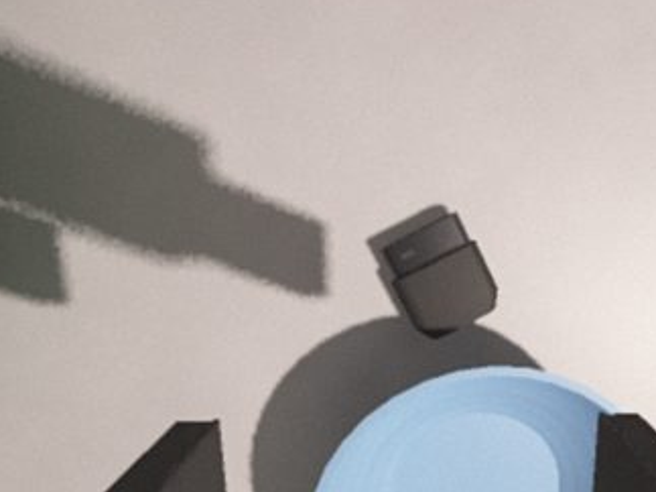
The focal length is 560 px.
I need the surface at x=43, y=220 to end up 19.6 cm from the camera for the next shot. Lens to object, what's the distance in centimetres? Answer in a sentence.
The range from the camera to the surface at x=43, y=220 is 21 cm.
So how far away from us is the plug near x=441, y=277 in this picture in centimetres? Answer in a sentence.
In camera coordinates, the plug near x=441, y=277 has a depth of 18.6 cm.
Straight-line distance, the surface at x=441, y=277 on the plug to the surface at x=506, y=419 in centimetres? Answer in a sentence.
As the crow flies, the surface at x=441, y=277 on the plug to the surface at x=506, y=419 is 6.2 cm.
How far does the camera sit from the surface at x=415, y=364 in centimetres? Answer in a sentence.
Measured from the camera, the surface at x=415, y=364 is 20.1 cm away.
